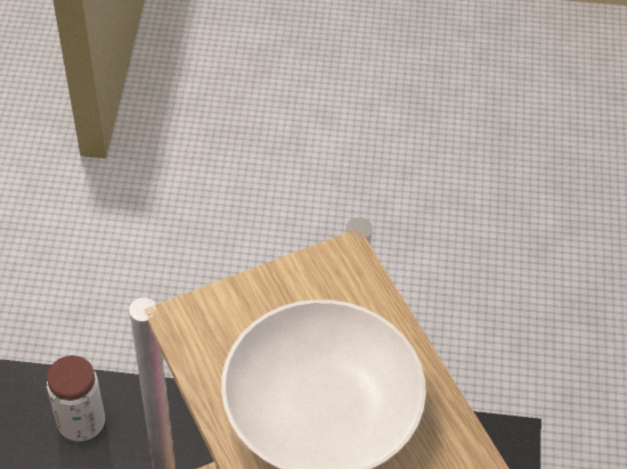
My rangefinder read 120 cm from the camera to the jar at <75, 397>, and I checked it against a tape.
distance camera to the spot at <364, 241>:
82 cm.
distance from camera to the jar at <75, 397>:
120 cm.
